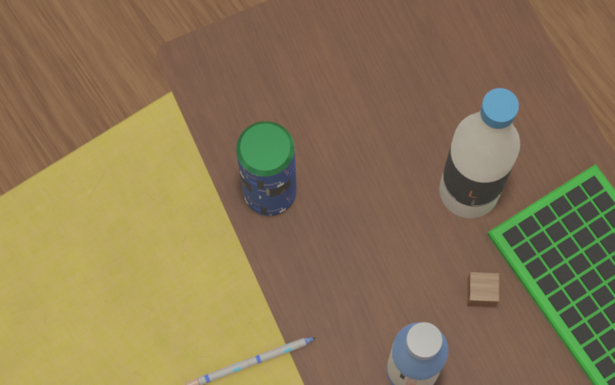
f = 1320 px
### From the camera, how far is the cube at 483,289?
About 1255 millimeters.

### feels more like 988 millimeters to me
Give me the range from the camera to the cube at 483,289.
About 1255 millimeters.

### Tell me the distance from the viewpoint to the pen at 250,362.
About 1255 millimeters.

